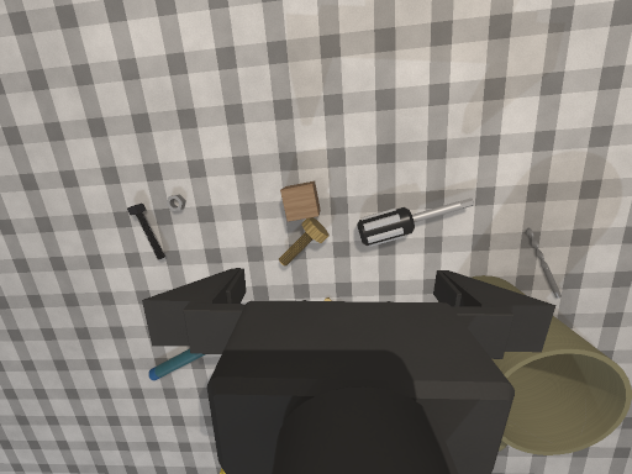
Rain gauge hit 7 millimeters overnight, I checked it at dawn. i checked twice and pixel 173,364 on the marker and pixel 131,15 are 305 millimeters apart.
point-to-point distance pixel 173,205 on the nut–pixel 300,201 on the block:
118 millimeters
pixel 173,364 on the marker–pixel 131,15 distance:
305 millimeters
